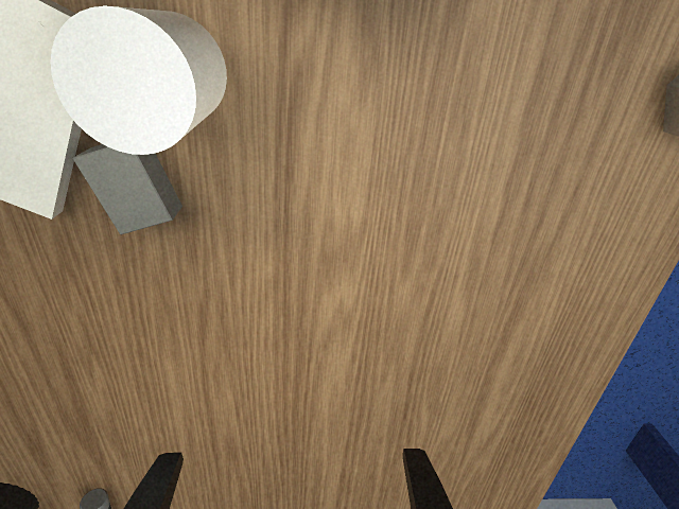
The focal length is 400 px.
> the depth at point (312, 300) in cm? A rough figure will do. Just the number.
24
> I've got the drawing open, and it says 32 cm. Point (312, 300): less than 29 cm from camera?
no
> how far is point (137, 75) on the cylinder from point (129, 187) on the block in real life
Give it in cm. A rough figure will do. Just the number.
9
